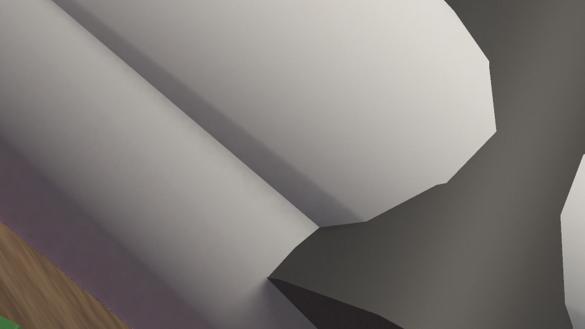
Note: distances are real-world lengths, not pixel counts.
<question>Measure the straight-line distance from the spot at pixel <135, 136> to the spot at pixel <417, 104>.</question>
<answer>It's about 5.8 centimetres.</answer>
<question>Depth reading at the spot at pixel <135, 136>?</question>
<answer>Roughly 17.1 centimetres from the viewpoint.</answer>
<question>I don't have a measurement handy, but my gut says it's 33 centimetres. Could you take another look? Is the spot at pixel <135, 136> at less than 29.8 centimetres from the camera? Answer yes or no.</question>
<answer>yes</answer>
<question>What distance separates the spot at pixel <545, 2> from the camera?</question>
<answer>About 22.7 centimetres.</answer>
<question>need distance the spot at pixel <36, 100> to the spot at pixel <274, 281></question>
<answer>About 6.3 centimetres.</answer>
